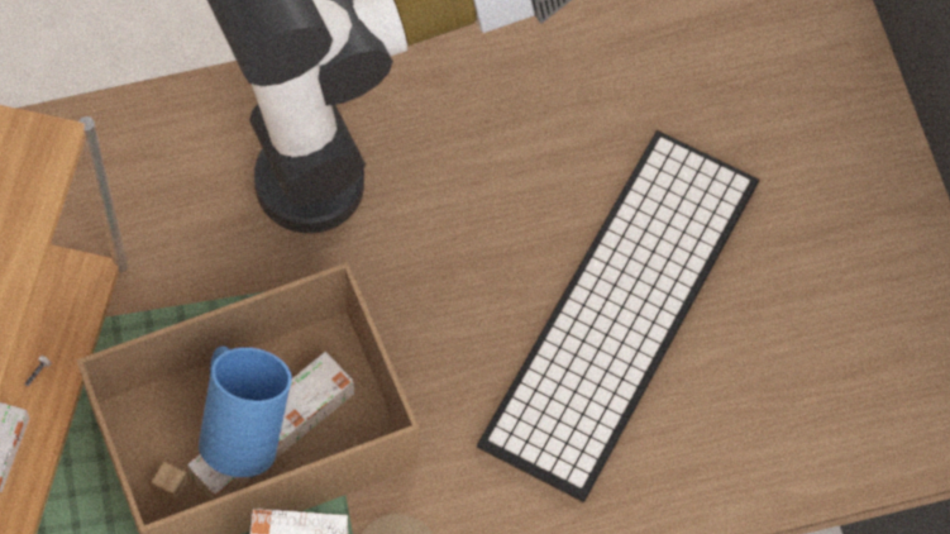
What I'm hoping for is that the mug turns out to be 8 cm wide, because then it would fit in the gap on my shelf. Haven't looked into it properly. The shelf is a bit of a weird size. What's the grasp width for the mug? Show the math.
Distance from the camera ~ 232.9 cm
Edges: (205, 406), (283, 418)
Apparent size = sqrt((283 - 205)**2 + (418 - 406)**2) = 79 px
Focal length ~ 2300 px
Physical size = distance from the camera * apparent size / focal length = 232.9 * 79 / 2300 = 8.0 cm
